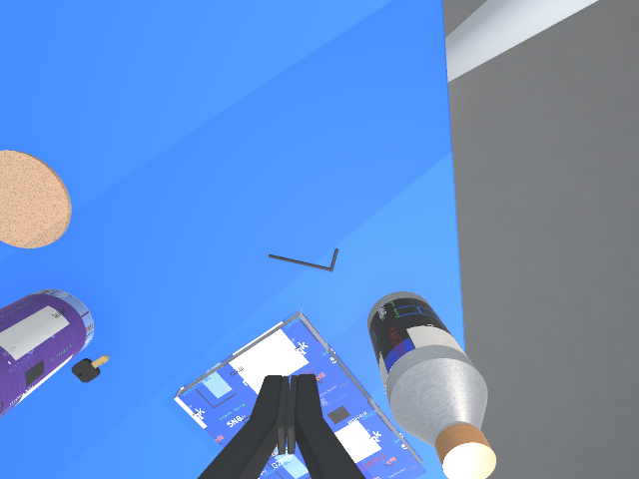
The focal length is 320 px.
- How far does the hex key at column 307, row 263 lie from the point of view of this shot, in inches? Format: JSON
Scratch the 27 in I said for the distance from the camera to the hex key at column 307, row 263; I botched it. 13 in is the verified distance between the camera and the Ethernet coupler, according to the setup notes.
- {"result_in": 12.3}
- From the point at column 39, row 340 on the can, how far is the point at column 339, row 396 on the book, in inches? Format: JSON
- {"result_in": 10.9}
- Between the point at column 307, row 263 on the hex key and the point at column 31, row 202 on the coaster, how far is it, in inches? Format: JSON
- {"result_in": 10.2}
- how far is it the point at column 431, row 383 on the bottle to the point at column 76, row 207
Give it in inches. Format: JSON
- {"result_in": 13.3}
